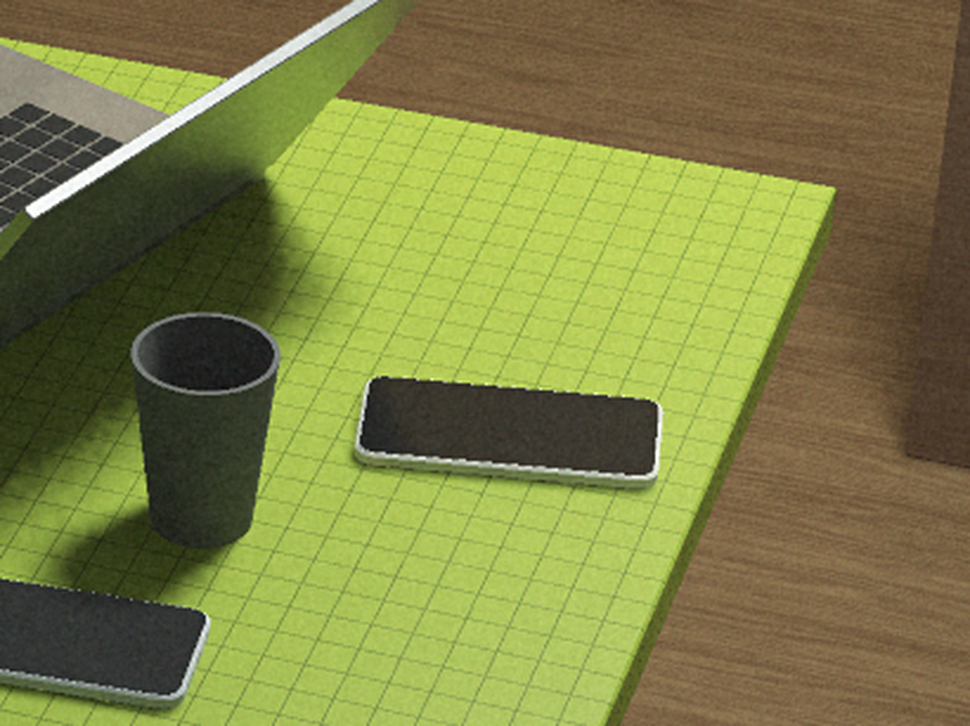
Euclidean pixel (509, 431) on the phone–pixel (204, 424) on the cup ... 0.2 metres.
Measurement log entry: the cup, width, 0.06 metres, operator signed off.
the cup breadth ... 0.06 metres.
